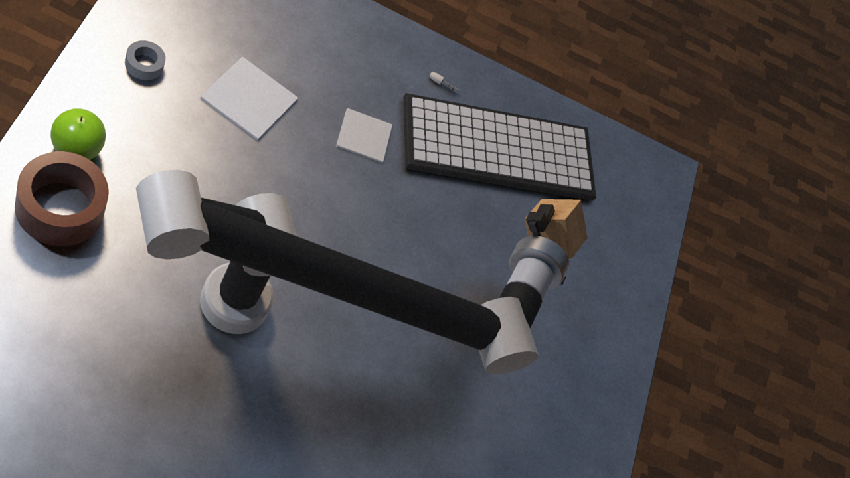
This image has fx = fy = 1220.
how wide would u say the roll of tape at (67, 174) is 0.1 m
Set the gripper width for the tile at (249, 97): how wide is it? 0.1 m
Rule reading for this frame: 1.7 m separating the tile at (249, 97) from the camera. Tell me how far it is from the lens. 1.7 m
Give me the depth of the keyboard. 1.8 m
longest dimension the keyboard 0.3 m
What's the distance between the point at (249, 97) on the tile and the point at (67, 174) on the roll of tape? 0.3 m
